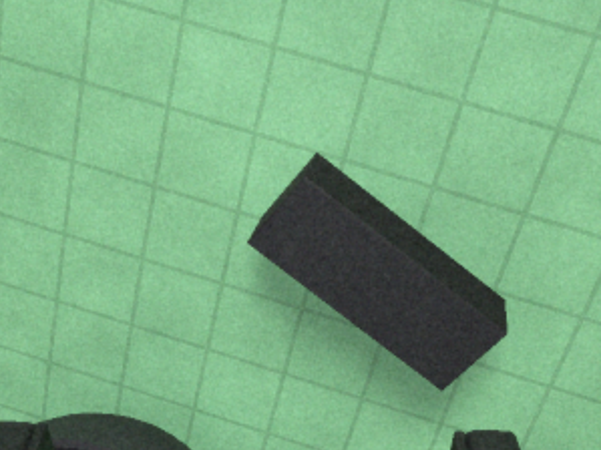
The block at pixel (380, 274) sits 7 inches from the camera.
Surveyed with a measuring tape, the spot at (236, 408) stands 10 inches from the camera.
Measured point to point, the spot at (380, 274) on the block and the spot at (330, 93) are 2 inches apart.
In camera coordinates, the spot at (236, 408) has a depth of 10 inches.
